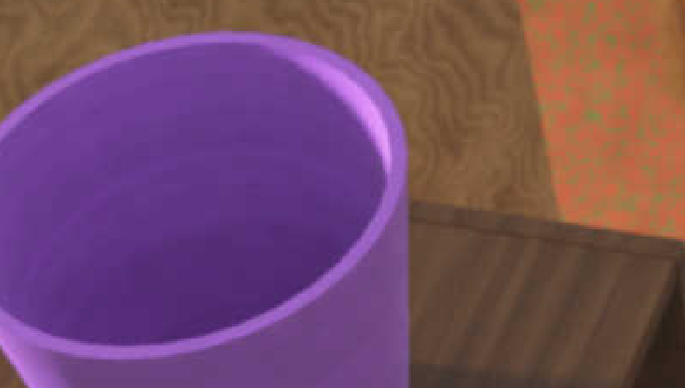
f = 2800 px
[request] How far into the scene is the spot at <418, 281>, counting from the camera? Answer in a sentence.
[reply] The camera sees the spot at <418, 281> at a depth of 0.6 metres.
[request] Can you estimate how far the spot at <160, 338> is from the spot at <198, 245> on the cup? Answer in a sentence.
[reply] The Euclidean distance from the spot at <198, 245> on the cup to the spot at <160, 338> measures 0.02 metres.
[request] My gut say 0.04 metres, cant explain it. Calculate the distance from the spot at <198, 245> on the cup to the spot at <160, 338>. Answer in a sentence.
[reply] Measured in 3D, the distance from the spot at <198, 245> on the cup to the spot at <160, 338> is 0.02 metres.
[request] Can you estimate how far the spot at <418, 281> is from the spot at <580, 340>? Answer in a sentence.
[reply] From the spot at <580, 340> to the spot at <418, 281> it is 0.04 metres.
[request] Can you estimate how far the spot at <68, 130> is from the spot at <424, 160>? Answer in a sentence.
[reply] Measured point to point, the spot at <424, 160> and the spot at <68, 130> are 0.73 metres apart.
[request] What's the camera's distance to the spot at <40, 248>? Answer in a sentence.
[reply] The spot at <40, 248> sits 0.55 metres from the camera.
